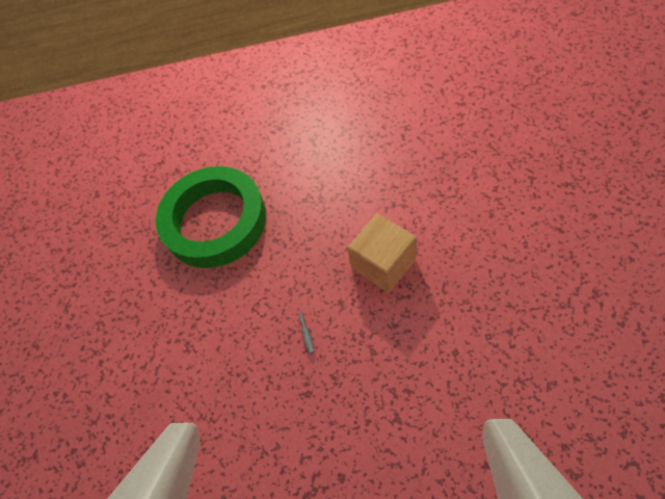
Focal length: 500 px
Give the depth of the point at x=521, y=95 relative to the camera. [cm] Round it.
56 centimeters or so.
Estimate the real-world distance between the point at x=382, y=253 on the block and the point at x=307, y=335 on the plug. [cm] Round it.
~10 centimeters
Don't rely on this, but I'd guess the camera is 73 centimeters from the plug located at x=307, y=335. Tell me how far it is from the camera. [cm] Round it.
It's roughly 45 centimeters from the lens.
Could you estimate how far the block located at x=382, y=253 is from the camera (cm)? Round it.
It's 44 centimeters away.
